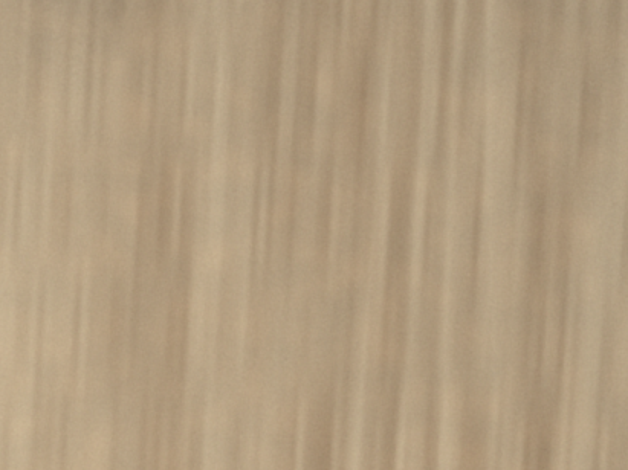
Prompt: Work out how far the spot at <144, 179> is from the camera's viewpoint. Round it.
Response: About 0.21 m.

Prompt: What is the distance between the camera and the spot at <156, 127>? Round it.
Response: About 0.21 m.

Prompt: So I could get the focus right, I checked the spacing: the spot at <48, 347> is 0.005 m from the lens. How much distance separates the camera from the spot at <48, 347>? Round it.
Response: I think there's been a mix-up: it looks like 0.21 m, not 0.005 m.

